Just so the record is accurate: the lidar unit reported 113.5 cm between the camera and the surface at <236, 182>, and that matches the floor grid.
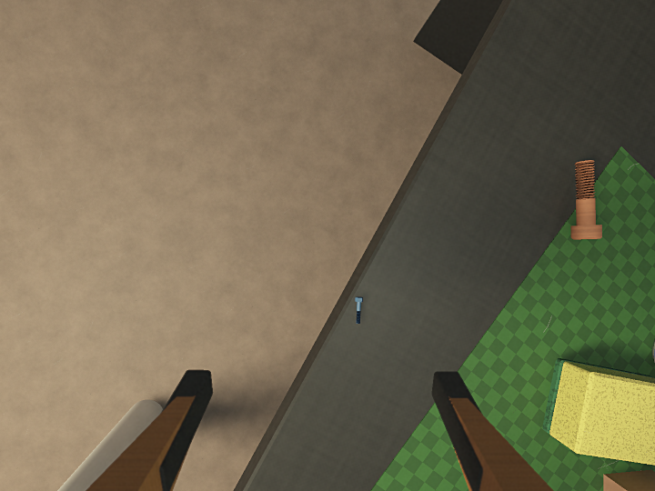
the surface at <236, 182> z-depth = 113.5 cm
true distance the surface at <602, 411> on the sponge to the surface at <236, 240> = 101.5 cm
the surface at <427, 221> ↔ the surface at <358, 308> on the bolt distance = 9.6 cm
